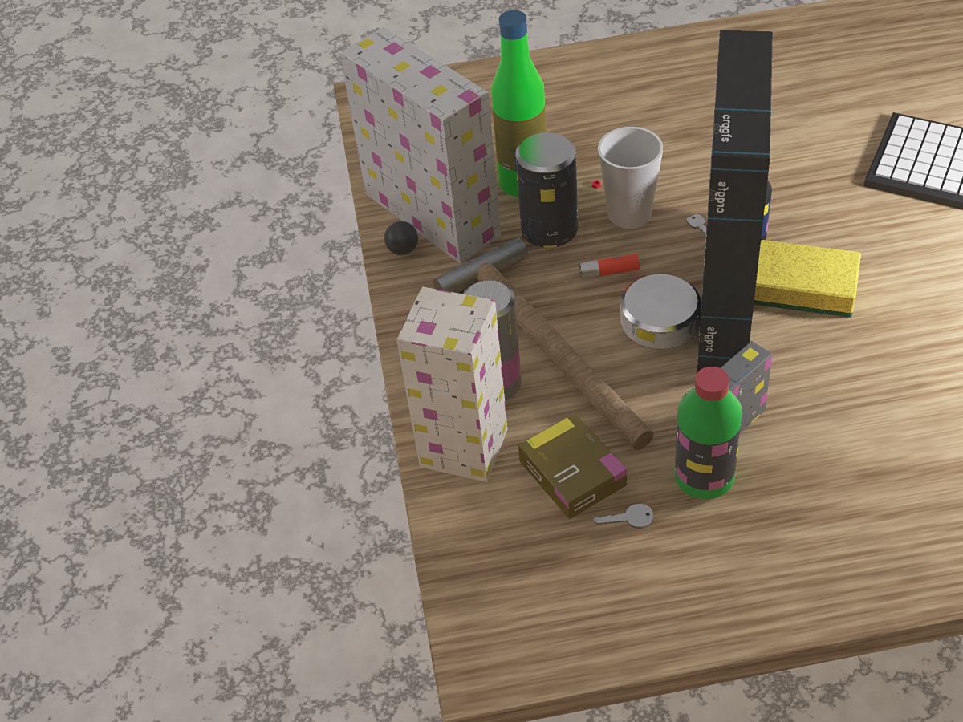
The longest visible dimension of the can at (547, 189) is 0.4 feet.
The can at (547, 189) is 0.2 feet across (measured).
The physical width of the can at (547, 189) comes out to 0.2 feet.
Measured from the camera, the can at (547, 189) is 4.7 feet away.
